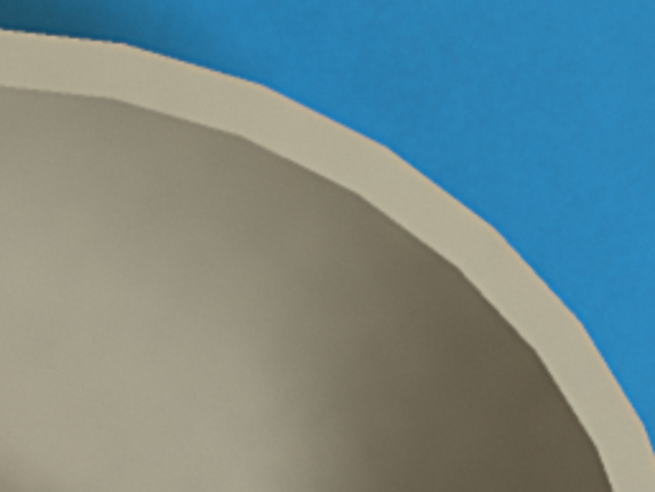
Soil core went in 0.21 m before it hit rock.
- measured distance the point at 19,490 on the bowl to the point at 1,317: 0.014 m.
